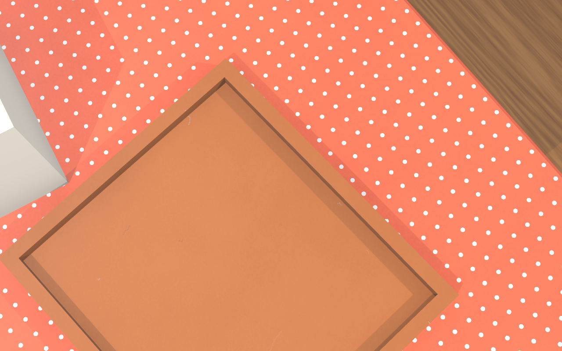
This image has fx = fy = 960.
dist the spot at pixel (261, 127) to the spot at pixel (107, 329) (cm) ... 11.4
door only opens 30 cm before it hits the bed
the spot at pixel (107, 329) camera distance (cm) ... 42
